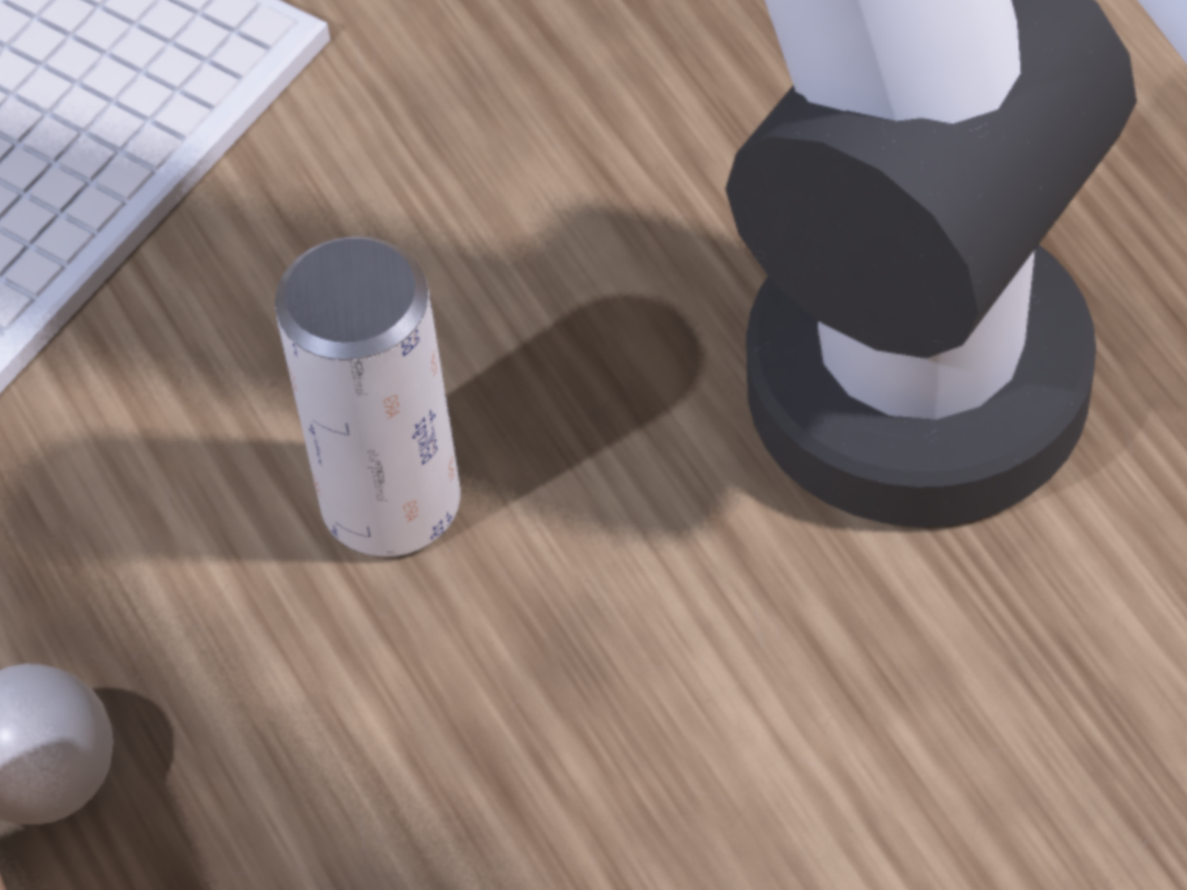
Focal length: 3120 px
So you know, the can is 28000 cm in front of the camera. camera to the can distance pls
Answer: That 28000 cm doesn't fit this picture. I'd estimate 108.2 cm.
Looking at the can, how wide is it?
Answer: ~5.2 cm
